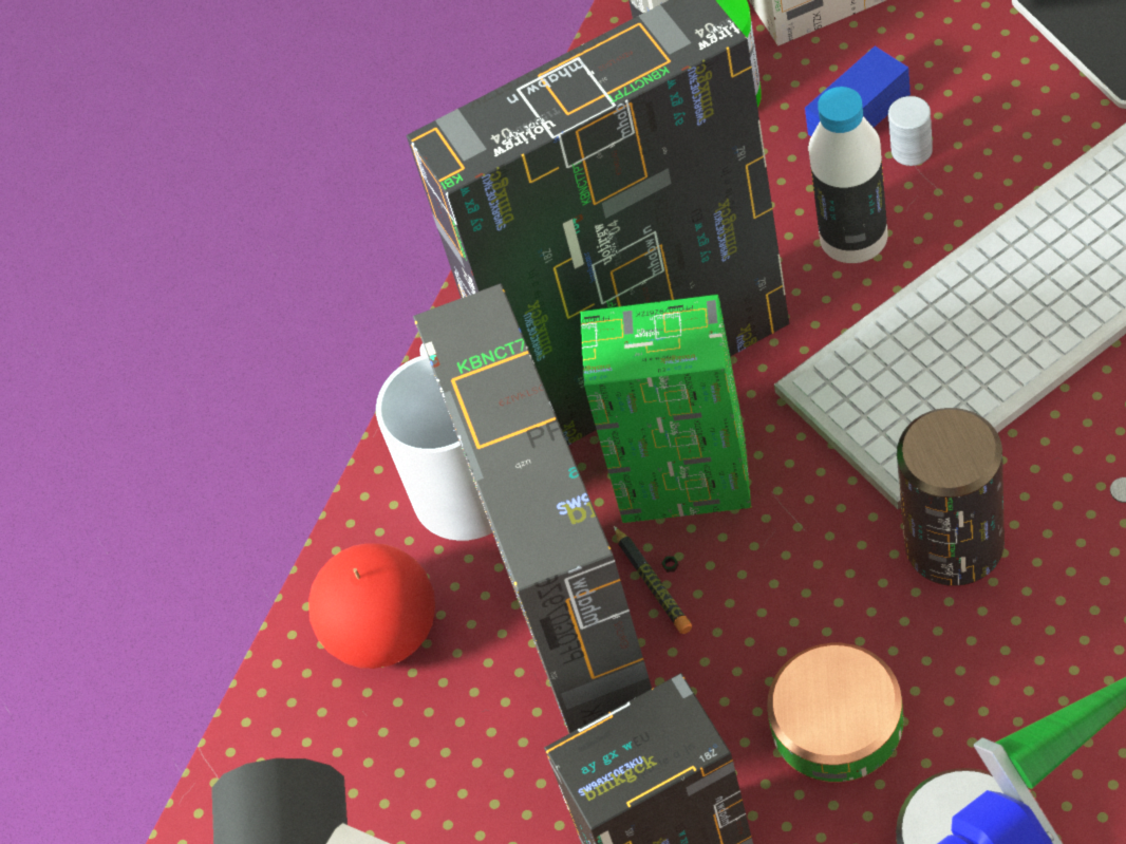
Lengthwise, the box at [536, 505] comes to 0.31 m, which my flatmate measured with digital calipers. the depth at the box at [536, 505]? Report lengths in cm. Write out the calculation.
Actual span ≈ 31.0 cm, as given
Opposite edges: (459, 299), (615, 708)
Span in pixels = √((615 − 459)² + (708 − 299)²) = 438 px
Focal length ≈ 2440 px
Depth = focal length × actual span / span in pixels = 2440 × 31.0 / 438 = 172.7 cm
